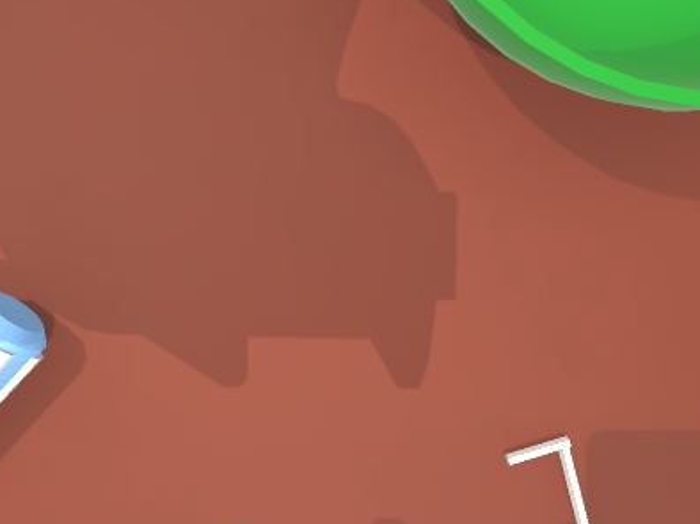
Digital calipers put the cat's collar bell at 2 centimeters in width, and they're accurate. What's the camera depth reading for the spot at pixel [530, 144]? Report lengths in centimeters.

15.7 centimeters

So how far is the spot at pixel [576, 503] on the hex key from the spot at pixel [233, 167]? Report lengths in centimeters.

13 centimeters

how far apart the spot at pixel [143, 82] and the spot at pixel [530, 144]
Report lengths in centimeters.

10.3 centimeters

